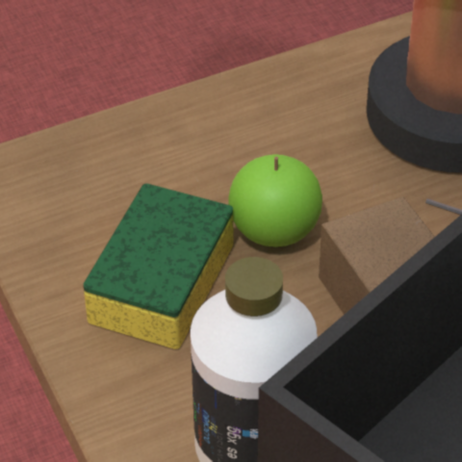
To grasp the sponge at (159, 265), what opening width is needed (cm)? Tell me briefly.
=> Just about 7 cm.
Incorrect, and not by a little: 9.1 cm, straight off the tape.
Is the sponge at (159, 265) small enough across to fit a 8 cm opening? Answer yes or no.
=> no
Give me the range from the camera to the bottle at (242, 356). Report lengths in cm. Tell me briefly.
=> 98.6 cm.
